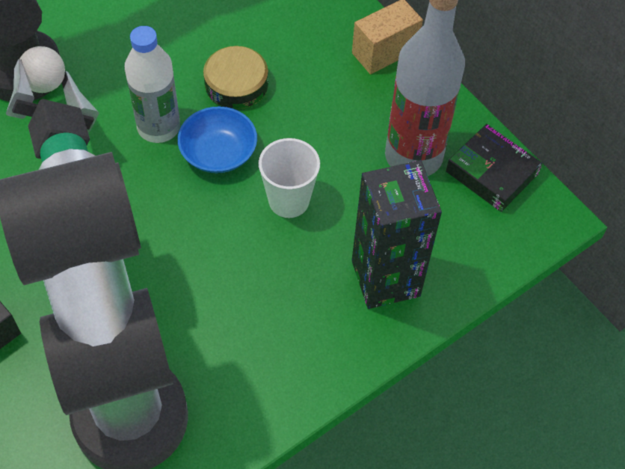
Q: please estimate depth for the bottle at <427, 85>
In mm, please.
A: approximately 1162 mm
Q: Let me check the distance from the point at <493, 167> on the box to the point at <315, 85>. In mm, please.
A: approximately 270 mm
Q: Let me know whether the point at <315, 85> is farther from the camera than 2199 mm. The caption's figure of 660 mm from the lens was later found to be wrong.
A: no
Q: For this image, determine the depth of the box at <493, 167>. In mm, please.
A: approximately 1300 mm
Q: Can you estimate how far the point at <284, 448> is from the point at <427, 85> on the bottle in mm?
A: approximately 433 mm
